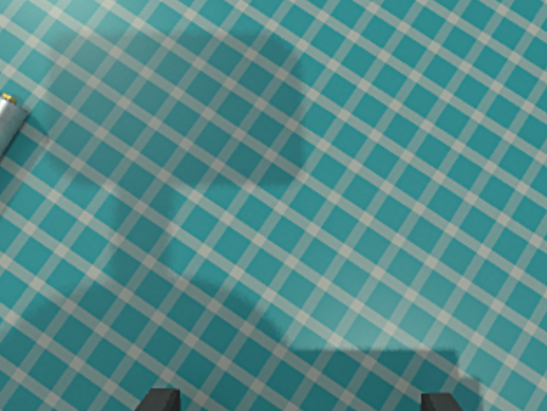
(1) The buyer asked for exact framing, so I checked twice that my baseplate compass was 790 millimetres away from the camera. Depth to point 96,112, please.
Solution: 124 millimetres
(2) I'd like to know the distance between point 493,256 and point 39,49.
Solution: 138 millimetres
